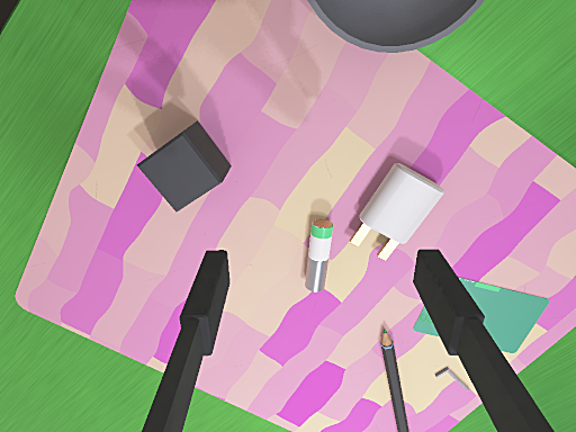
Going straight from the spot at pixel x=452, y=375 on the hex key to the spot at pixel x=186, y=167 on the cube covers 10.4 inches.
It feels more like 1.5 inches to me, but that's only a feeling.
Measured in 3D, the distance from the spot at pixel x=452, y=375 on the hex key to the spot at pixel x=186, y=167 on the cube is 10.4 inches.
